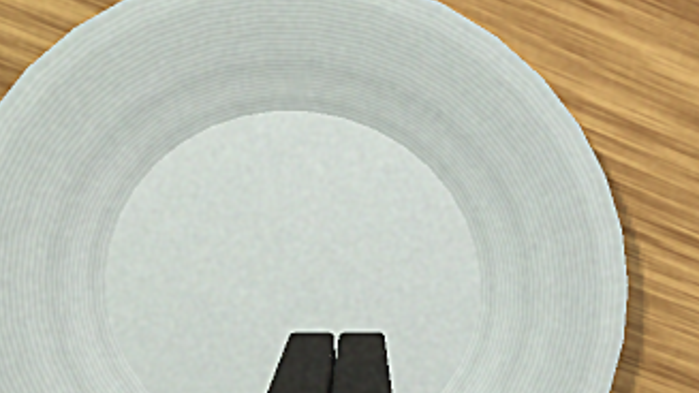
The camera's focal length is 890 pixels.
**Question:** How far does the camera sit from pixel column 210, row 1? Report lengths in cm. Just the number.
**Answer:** 26.9

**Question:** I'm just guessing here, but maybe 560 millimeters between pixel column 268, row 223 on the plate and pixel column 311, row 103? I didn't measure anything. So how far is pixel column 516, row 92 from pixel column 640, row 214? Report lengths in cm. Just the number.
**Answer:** 6.7

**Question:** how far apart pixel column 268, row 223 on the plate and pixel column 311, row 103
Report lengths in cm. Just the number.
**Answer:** 4.4

